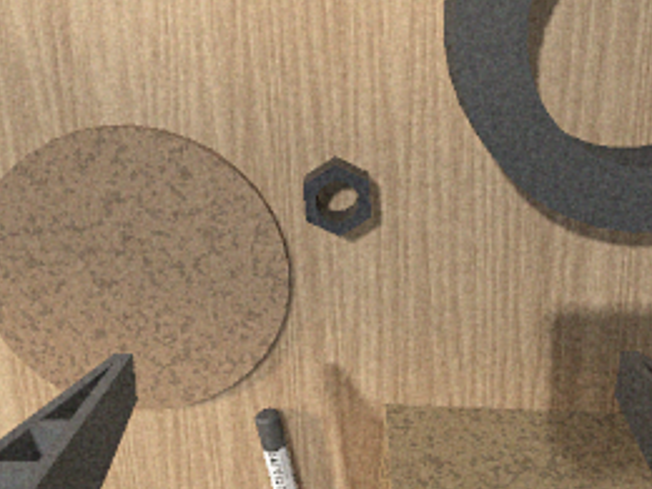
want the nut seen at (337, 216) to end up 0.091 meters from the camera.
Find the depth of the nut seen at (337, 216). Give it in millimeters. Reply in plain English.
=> 218 mm or so.
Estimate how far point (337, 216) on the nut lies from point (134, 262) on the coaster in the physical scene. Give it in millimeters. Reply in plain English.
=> They're about 64 mm apart.
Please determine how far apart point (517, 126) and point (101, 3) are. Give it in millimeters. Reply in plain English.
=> Around 119 mm, point to point.
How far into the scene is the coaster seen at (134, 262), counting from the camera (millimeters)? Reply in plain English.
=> Maybe 228 mm.
